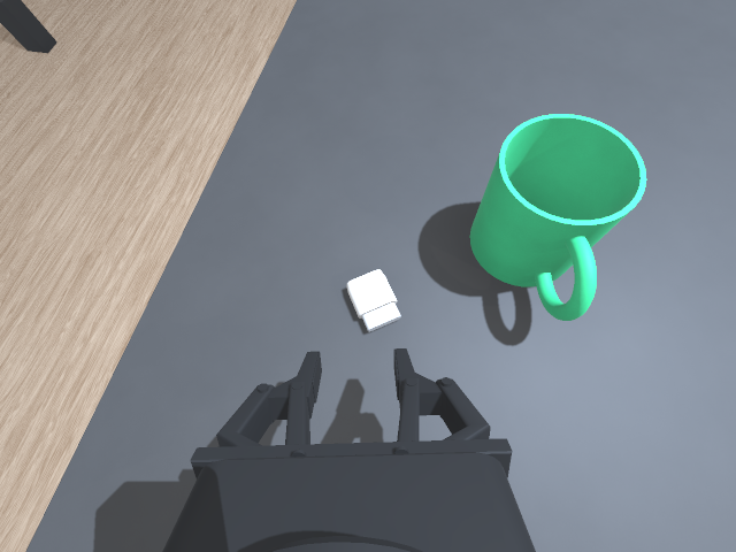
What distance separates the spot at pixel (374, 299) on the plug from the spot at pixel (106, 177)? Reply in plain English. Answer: Around 1.411 meters.
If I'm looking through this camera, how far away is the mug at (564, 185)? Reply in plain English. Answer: Depth: 0.25 meters.
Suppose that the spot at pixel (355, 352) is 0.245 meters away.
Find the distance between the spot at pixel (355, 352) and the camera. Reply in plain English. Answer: Using the given value, 0.245 meters.
